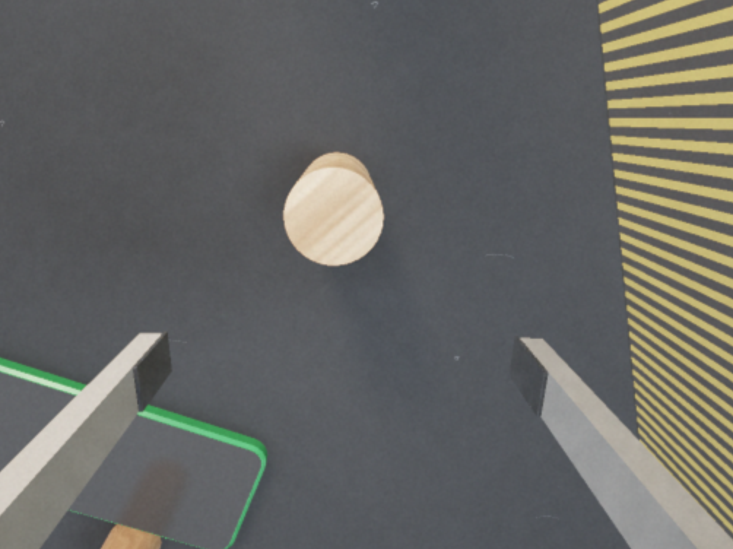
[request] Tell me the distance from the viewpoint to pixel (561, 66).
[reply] About 18 centimeters
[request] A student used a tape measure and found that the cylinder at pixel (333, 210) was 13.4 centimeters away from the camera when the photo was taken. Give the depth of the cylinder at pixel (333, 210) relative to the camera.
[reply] 13.4 centimeters
